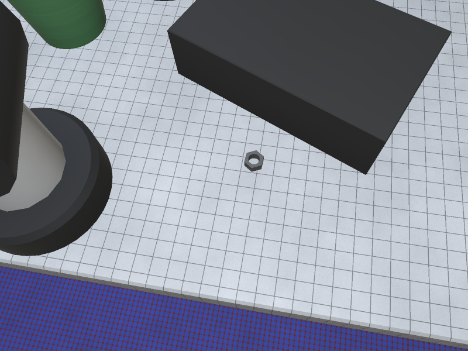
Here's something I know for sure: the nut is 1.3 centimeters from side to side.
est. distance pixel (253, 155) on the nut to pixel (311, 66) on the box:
7.5 centimeters.
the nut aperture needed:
1.3 centimeters.
